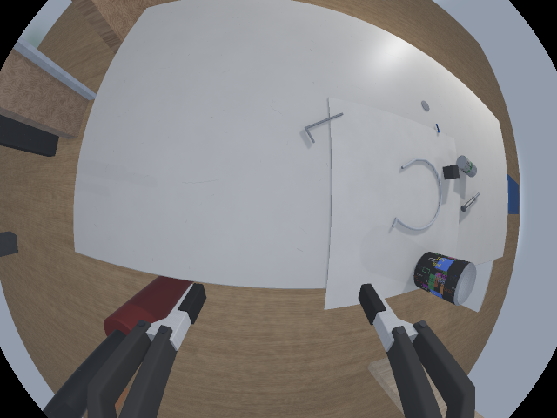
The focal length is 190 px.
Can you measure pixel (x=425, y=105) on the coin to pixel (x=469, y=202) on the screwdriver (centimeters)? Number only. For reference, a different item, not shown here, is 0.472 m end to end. 24.9
